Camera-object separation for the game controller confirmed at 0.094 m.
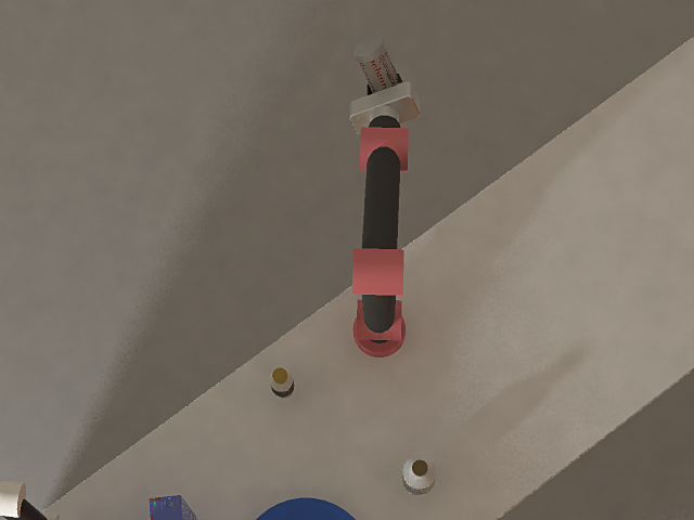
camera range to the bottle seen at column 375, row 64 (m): 3.43
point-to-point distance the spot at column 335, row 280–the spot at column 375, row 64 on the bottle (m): 1.03
